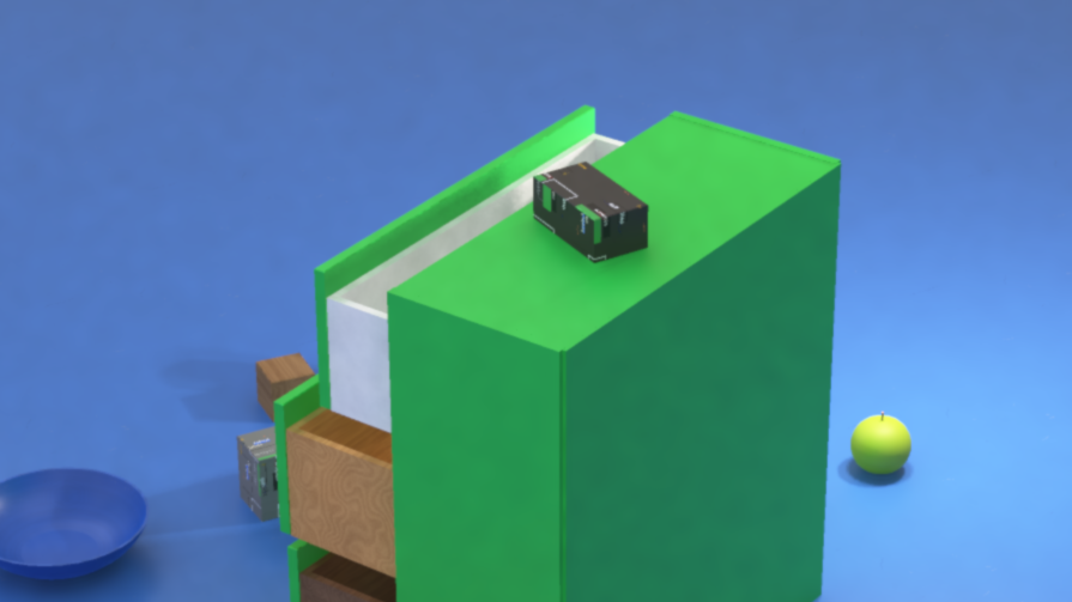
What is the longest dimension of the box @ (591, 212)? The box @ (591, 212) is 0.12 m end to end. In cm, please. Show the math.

Actual size = 12.0 cm (from the question)
No estimate is needed, so the answer is 12.0 cm.
